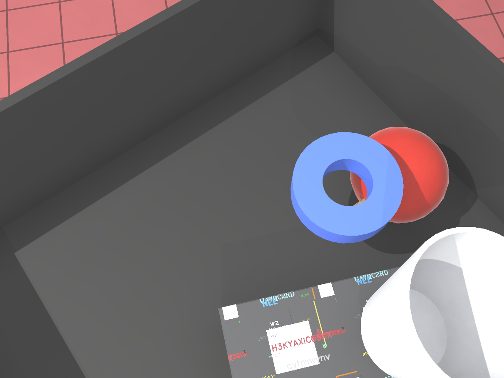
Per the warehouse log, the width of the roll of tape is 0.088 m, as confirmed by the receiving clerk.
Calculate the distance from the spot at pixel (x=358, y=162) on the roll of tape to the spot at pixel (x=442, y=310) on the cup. 0.139 m
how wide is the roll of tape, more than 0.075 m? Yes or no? Yes
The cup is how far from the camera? 0.434 m
